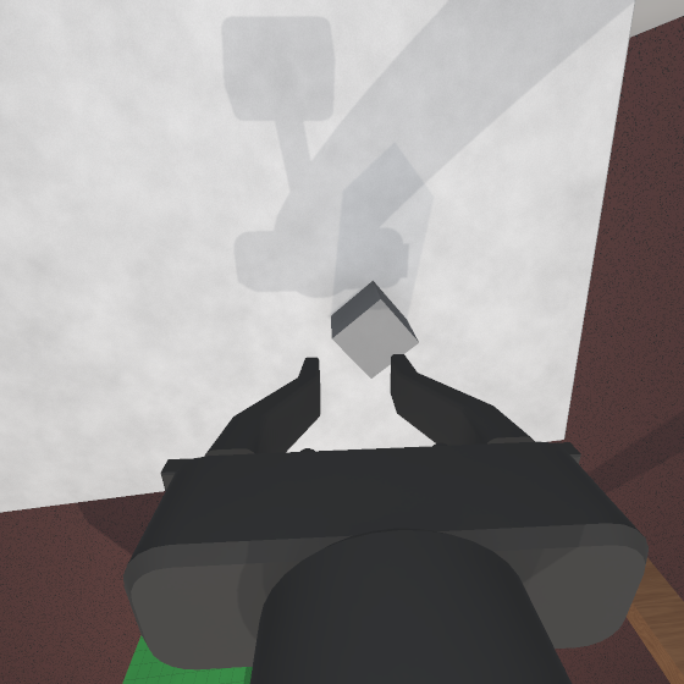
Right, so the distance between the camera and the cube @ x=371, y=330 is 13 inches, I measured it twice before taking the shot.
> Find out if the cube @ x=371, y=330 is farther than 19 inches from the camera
no
